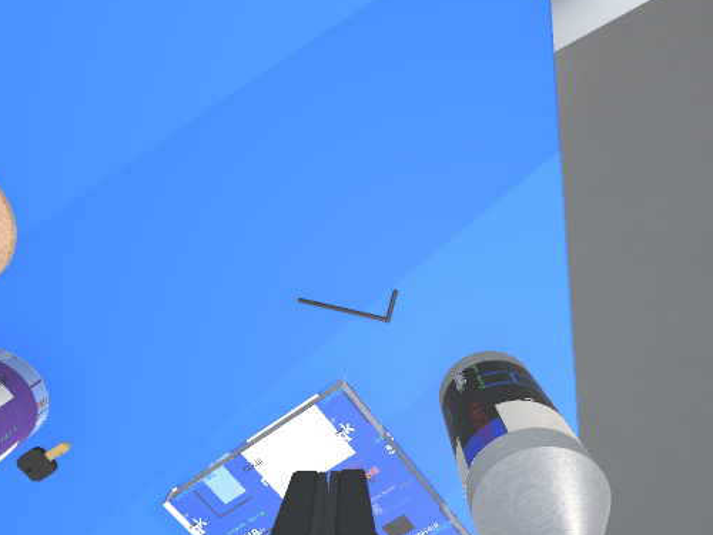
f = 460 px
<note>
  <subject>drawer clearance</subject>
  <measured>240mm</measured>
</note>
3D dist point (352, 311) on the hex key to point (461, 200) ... 103mm
